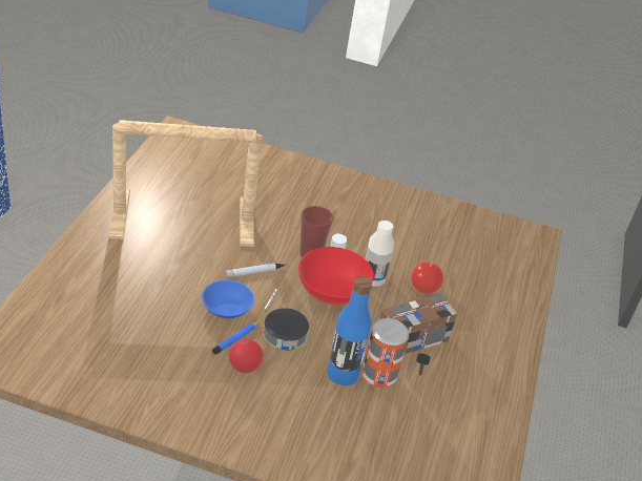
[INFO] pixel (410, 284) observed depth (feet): 6
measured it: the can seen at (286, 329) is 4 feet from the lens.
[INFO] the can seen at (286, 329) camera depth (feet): 4
